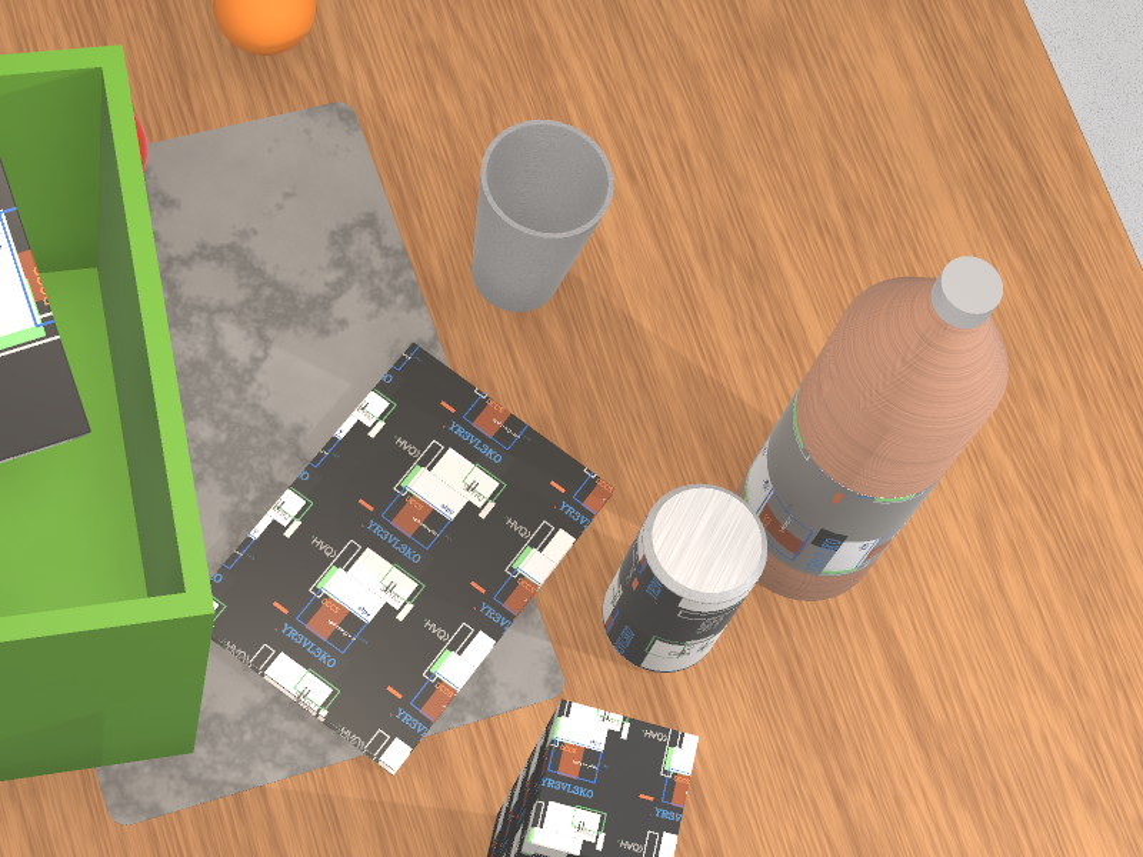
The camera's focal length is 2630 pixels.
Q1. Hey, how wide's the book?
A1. 14 centimeters

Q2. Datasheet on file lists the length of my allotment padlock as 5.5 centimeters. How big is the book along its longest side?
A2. 21 centimeters

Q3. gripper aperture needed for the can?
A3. 6 centimeters

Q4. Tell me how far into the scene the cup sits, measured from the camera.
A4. 150 centimeters

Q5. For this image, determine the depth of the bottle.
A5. 128 centimeters

